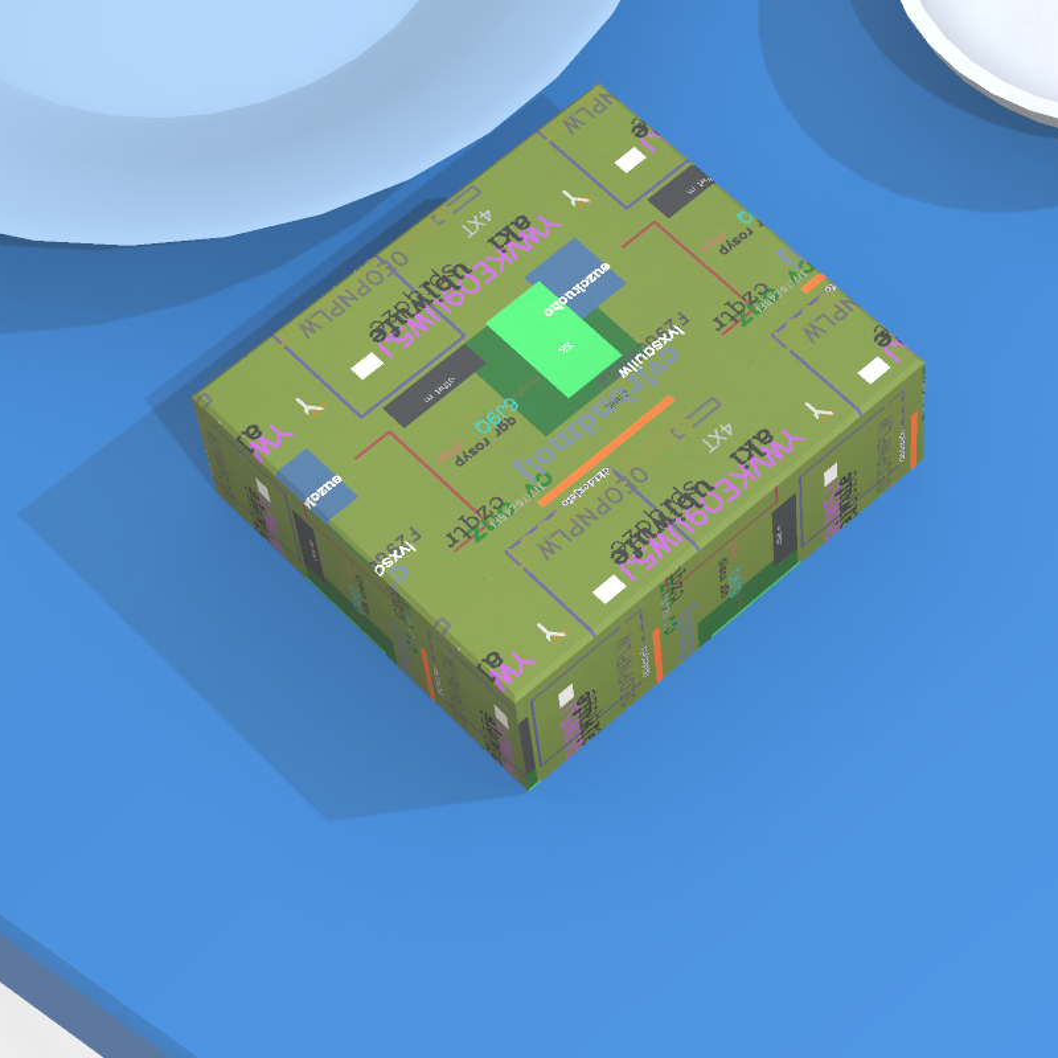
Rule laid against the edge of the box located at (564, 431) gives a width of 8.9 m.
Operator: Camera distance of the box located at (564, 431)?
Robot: 63.8 cm.
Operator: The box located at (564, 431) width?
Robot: Roughly 8.9 cm. The 8.9 m figure must have the wrong number or unit.
